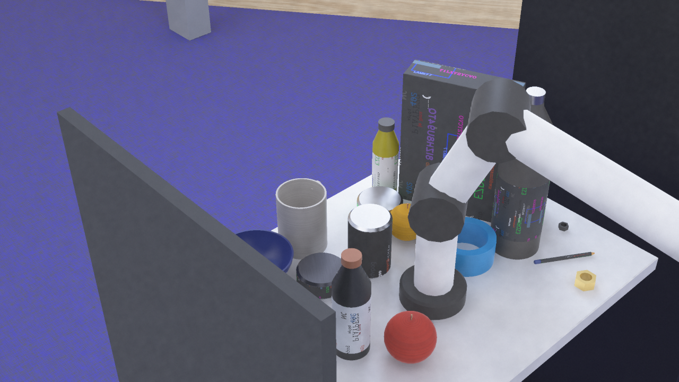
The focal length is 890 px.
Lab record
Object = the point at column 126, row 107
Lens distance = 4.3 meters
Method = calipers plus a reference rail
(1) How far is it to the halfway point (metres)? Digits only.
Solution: 2.15
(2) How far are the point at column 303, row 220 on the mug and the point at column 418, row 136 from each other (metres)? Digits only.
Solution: 0.32
